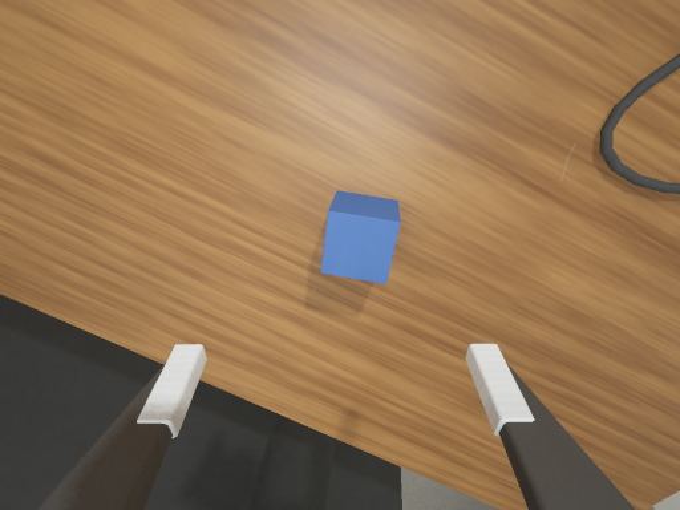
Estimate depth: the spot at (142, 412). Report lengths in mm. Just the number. 92
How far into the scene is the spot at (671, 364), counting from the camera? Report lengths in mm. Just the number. 230
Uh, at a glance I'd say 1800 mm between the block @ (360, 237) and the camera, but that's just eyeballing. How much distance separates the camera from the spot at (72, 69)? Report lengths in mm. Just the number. 189
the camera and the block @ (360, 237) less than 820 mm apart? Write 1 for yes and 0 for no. 1
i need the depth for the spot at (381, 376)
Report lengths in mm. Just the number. 263
